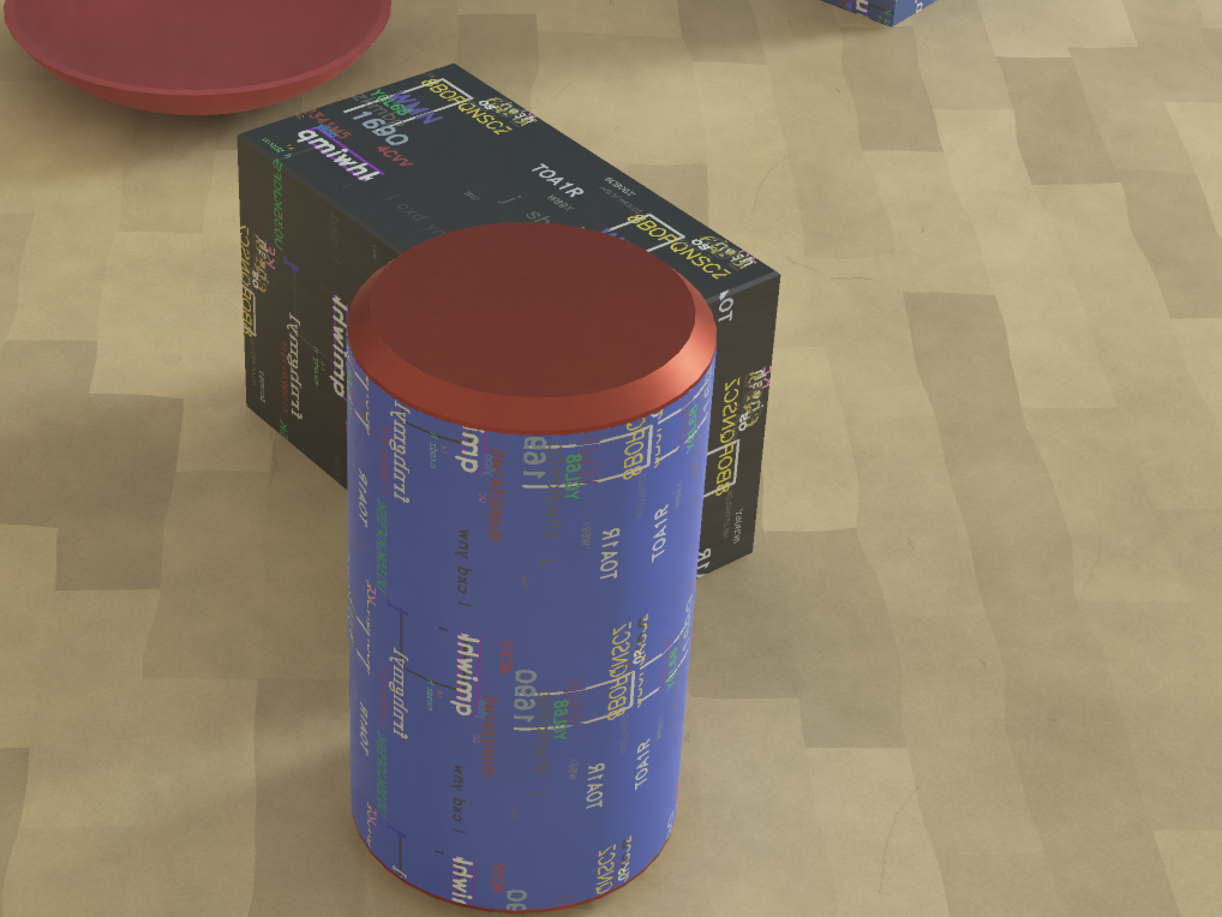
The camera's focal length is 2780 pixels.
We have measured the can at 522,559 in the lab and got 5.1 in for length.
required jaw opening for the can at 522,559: 2.5 in
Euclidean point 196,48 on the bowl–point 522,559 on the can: 14.5 in
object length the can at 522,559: 5.1 in
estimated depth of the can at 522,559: 18.7 in
